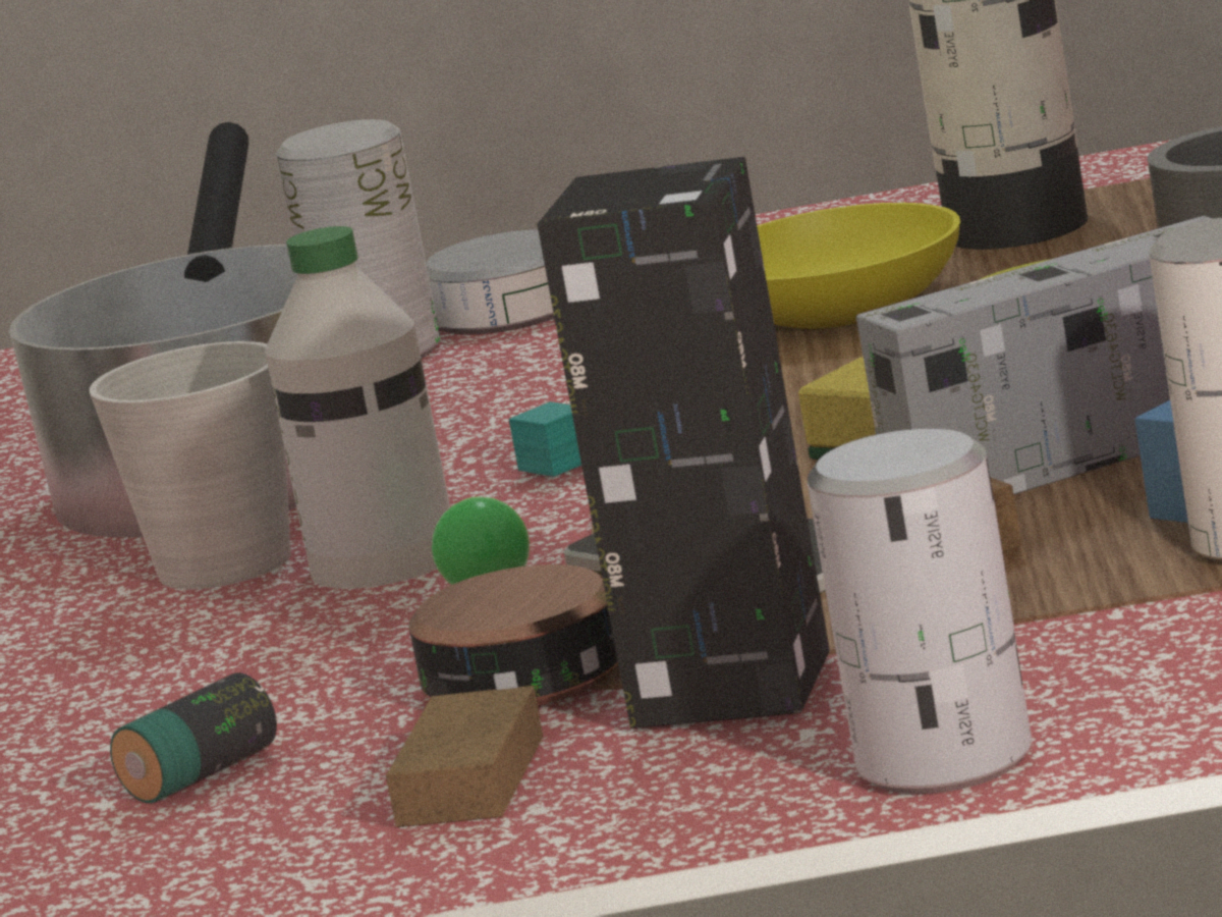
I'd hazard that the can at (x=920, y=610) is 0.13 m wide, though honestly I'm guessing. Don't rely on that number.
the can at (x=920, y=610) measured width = 0.07 m
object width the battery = 0.03 m
